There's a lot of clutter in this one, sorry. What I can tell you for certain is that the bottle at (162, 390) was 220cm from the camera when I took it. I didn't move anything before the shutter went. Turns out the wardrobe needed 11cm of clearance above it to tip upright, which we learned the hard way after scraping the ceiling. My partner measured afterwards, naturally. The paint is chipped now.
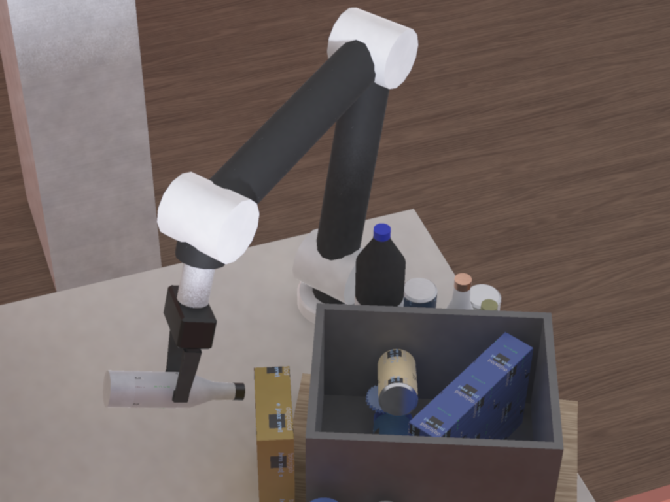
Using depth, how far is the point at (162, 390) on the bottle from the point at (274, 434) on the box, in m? 0.2 metres
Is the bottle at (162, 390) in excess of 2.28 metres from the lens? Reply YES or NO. NO
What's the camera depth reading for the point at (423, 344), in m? Depth: 2.35 metres.
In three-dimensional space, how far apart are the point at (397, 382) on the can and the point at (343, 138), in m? I get 0.43 metres.
